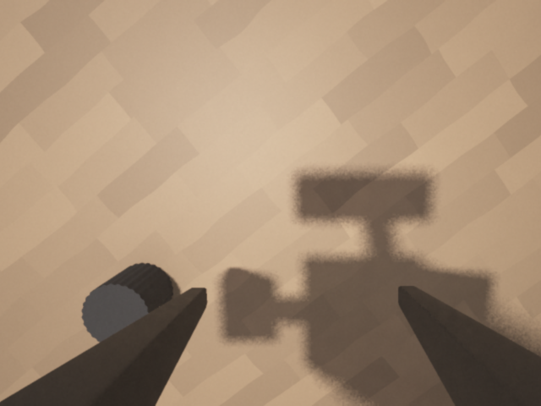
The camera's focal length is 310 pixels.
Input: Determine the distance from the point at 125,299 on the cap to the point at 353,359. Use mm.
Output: around 119 mm
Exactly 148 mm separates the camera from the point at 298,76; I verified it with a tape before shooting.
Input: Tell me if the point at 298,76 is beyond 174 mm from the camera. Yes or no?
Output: no
